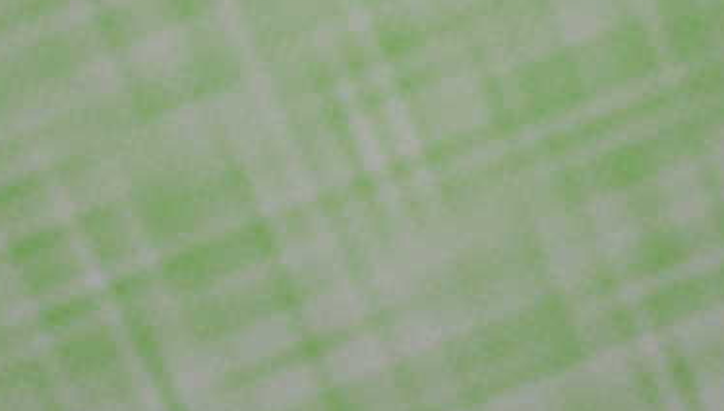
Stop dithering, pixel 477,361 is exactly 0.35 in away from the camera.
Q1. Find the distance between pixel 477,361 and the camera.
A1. It looks closer to 6.8 in, so I'd double-check that 0.35 in.

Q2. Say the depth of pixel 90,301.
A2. 6.6 in

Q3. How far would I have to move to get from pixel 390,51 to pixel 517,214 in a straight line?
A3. 0.9 in

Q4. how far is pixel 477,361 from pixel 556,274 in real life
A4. 0.5 in

